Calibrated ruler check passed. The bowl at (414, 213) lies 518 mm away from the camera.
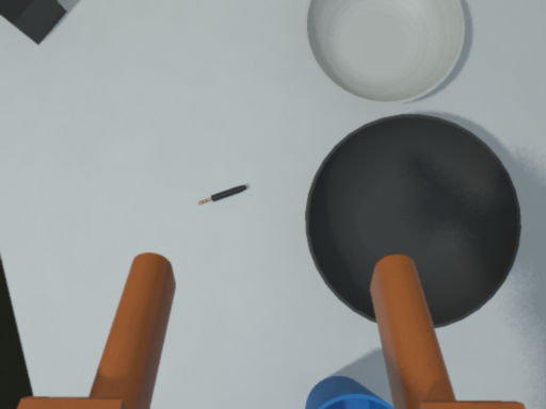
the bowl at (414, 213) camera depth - 518 mm
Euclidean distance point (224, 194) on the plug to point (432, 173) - 243 mm
